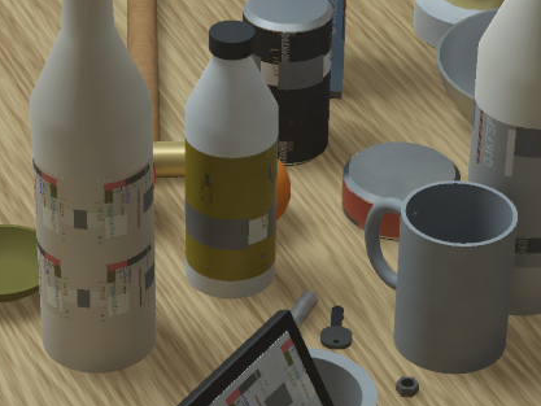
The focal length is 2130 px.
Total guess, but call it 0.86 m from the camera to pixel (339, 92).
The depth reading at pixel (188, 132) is 1.41 m.
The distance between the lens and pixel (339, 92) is 1.68 m.
